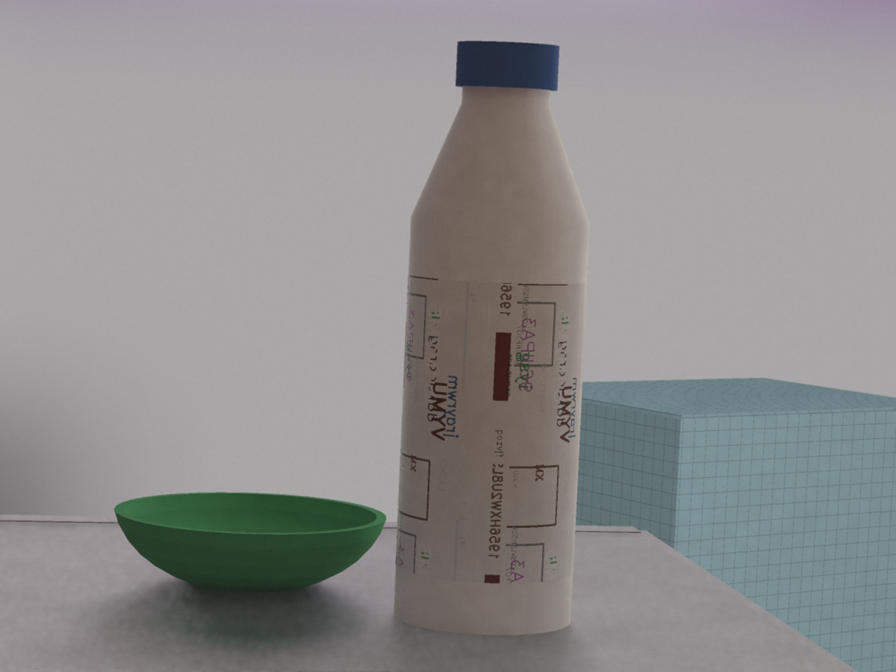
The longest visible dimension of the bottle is 6.7 inches.
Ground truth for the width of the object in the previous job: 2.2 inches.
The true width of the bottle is 2 inches.
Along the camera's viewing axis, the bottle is 27.2 inches out.
